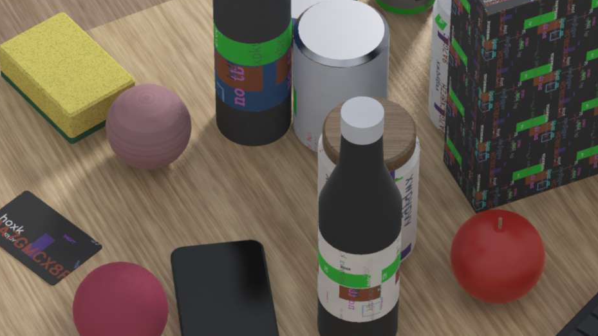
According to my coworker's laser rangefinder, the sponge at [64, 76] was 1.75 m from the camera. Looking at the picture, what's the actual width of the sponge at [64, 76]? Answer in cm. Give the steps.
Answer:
Depth = 175.0 cm, as given
Opposite edges: (32, 106), (94, 41)
Size in pixels = √((94 - 32)² + (106 - 41)²) = 90 px
Focal length ≈ 3020 px
Actual size = depth · size in pixels / focal length = 175.0 · 90 / 3020 = 5.2 cm
